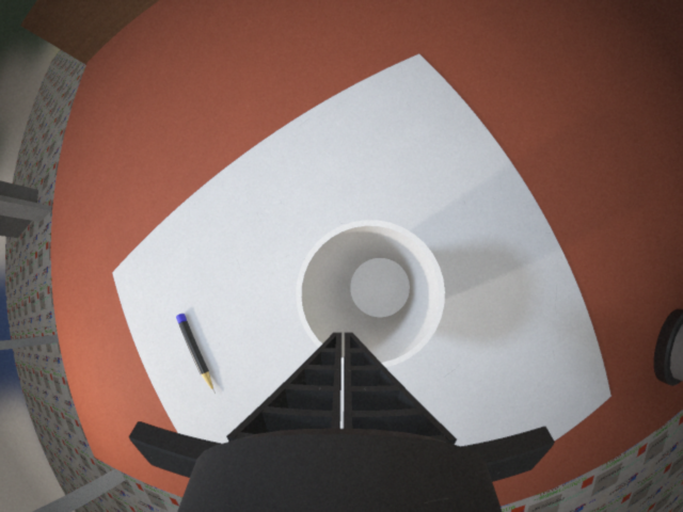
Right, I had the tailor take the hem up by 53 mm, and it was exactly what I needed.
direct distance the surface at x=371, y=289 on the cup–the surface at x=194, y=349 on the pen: 191 mm
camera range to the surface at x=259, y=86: 272 mm
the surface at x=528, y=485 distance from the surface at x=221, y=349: 364 mm
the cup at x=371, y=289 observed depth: 227 mm
